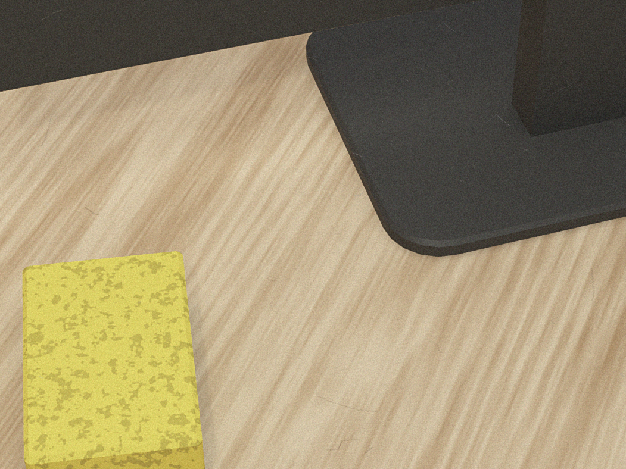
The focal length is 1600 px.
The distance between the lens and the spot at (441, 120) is 30 inches.
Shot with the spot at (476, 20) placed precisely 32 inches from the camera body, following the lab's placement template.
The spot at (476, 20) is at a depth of 32 inches.
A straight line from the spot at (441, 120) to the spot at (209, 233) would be 5 inches long.
